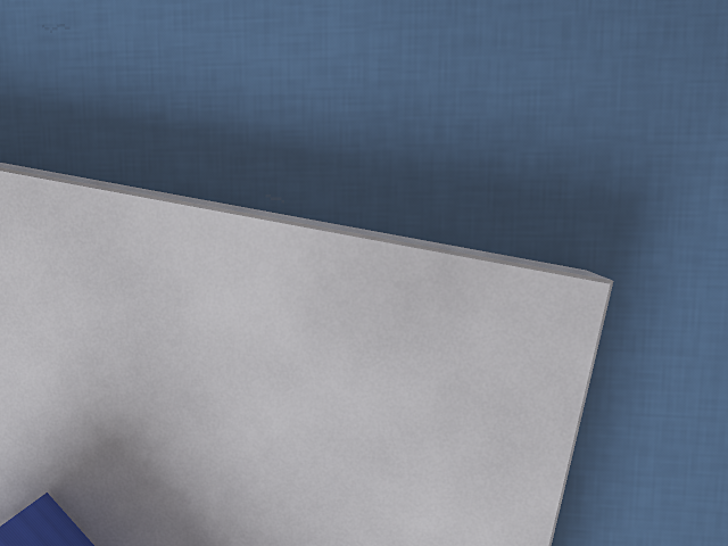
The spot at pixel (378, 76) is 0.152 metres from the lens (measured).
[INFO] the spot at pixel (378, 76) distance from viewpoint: 0.152 metres
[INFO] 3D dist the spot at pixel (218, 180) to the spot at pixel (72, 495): 0.091 metres
